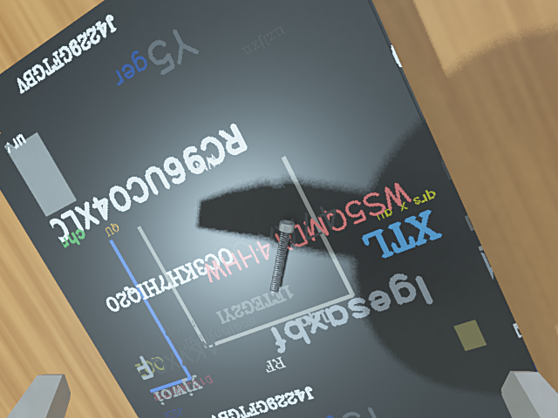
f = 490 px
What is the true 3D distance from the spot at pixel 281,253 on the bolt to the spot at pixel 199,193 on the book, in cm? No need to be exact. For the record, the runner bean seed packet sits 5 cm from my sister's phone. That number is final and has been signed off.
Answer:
~3 cm
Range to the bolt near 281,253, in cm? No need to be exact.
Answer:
The bolt near 281,253 sits about 15 cm away.
